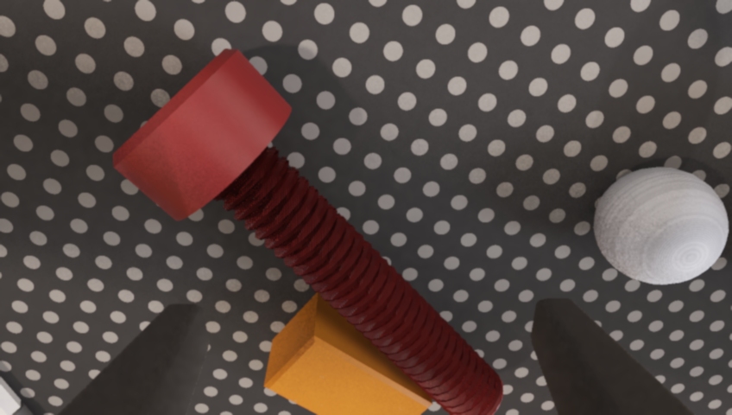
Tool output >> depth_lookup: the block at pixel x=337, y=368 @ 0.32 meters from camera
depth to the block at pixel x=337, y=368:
0.32 meters
